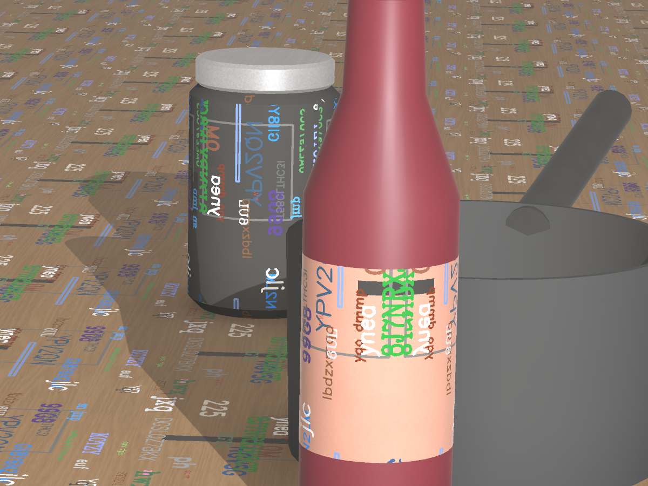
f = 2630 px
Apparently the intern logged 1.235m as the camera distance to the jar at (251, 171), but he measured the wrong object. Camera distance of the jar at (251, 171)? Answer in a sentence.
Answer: The jar at (251, 171) has a depth from the camera of 1.371m.
